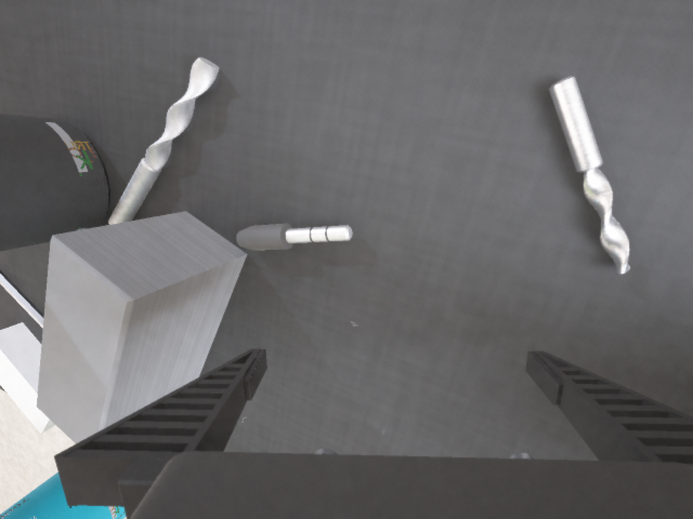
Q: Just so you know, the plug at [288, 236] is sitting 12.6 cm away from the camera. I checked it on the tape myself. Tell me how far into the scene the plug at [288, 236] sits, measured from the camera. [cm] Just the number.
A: 12.6
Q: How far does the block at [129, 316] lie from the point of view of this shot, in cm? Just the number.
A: 10
